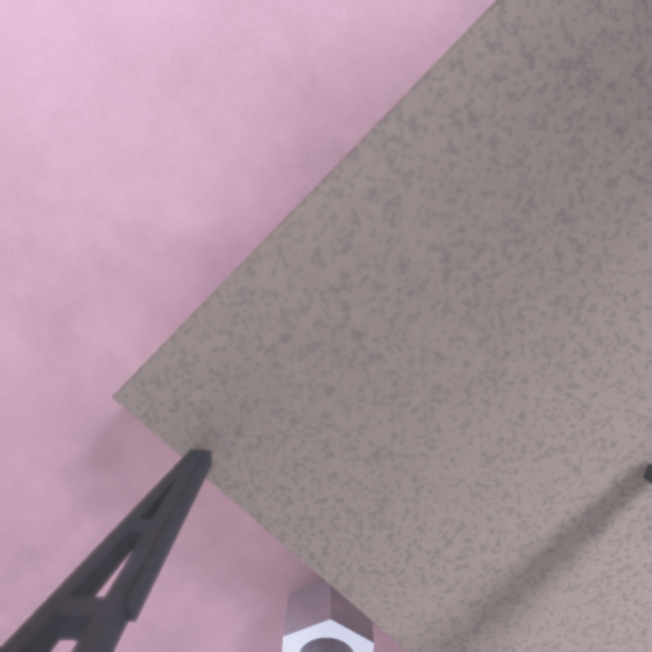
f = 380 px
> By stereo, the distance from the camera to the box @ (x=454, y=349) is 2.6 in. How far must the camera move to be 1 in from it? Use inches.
1.6 in
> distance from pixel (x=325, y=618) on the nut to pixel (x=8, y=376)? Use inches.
approximately 3.9 in
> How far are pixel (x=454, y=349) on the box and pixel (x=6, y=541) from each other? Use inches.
approximately 5.2 in
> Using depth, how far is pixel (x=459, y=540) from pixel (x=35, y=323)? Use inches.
approximately 4.2 in
